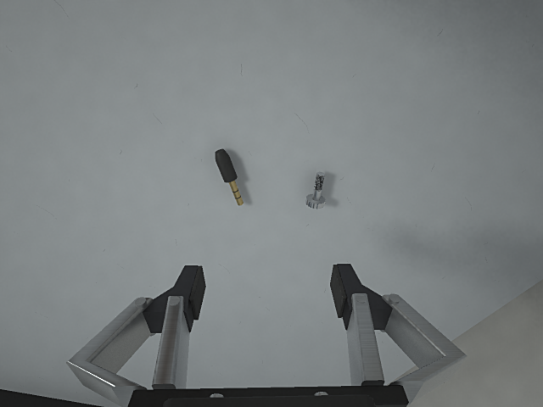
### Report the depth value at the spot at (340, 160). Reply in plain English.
The camera depth at the spot at (340, 160) is 0.26m.

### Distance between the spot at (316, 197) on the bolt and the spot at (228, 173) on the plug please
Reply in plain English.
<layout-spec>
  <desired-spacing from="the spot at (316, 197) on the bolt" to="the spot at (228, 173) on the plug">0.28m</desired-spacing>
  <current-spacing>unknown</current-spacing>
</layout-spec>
Straight-line distance, the spot at (316, 197) on the bolt to the spot at (228, 173) on the plug: 0.09m.

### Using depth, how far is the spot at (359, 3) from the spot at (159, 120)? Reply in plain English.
Measured in 3D, the distance from the spot at (359, 3) to the spot at (159, 120) is 0.18m.

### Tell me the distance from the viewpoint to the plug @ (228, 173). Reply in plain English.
The plug @ (228, 173) is at a depth of 0.25m.

